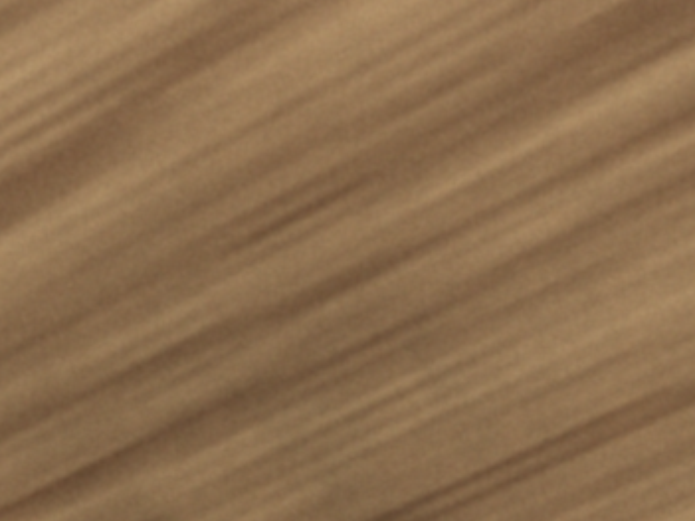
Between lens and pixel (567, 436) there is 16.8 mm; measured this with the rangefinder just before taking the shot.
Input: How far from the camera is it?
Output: I think there's been a mix-up: it looks like 16.8 centimetres, not 16.8 mm.
